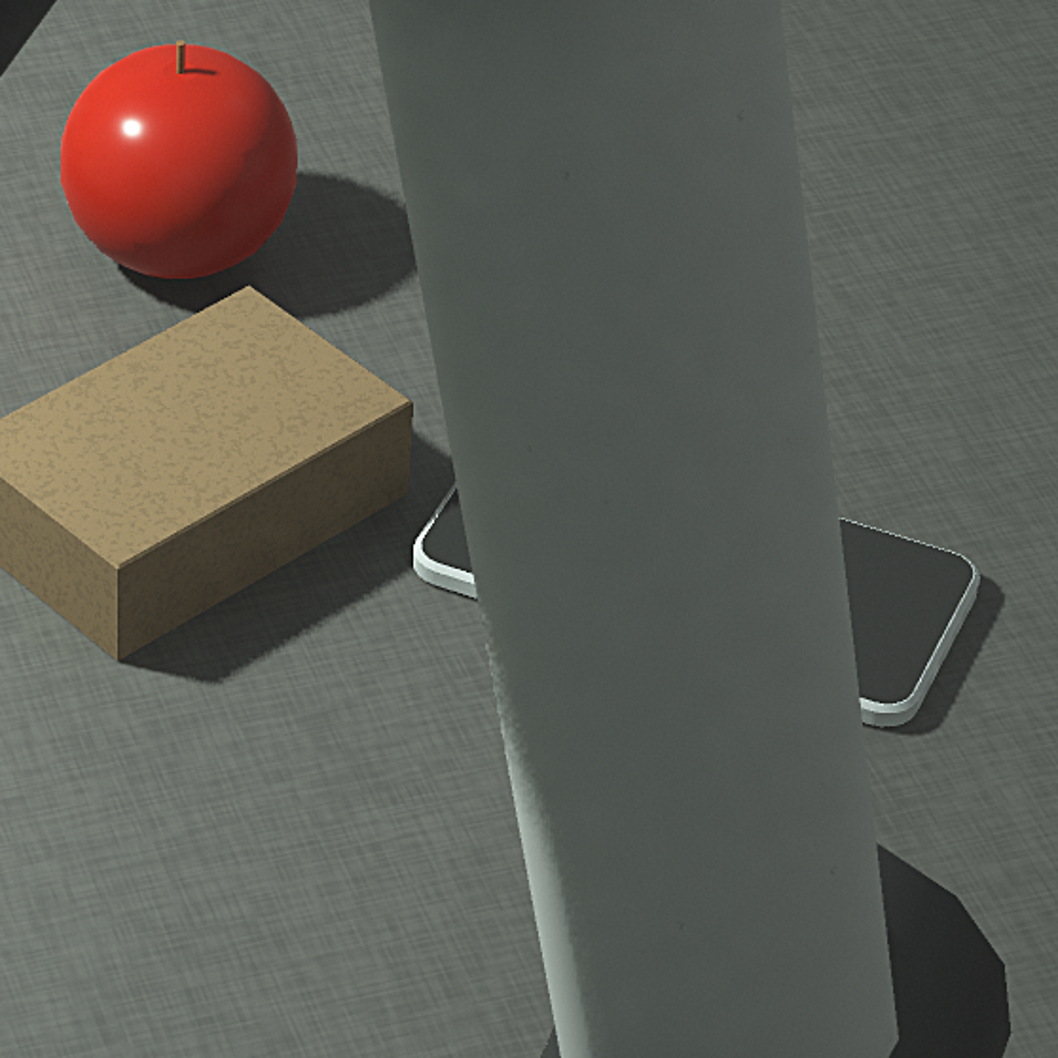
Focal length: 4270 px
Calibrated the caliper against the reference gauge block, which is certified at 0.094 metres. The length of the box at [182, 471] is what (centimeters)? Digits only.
11.6
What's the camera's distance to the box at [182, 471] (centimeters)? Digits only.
117.8
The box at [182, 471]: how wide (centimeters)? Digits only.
7.7
